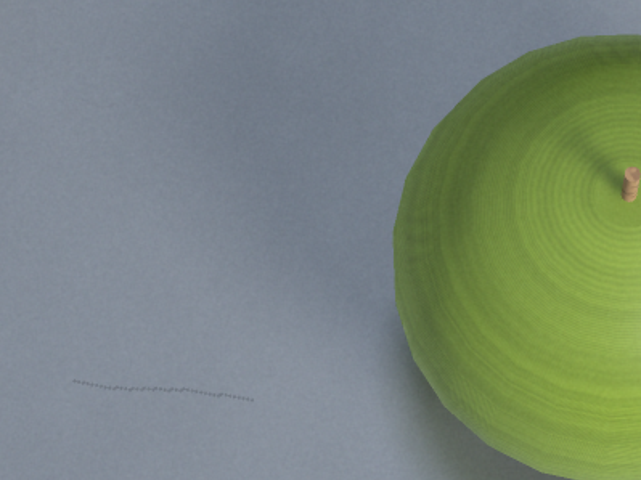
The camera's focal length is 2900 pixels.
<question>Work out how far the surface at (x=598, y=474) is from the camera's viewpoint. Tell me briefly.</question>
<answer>Close to 48.2 cm.</answer>
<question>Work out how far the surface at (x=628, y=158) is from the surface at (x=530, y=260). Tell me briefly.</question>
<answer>About 2.3 cm, straight-line.</answer>
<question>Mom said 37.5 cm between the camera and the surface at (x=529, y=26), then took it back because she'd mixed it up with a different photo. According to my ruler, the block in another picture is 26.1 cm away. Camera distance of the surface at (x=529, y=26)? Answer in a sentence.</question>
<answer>It's roughly 54.7 cm from the lens.</answer>
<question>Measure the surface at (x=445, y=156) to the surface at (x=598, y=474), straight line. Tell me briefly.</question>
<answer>About 5.9 cm apart.</answer>
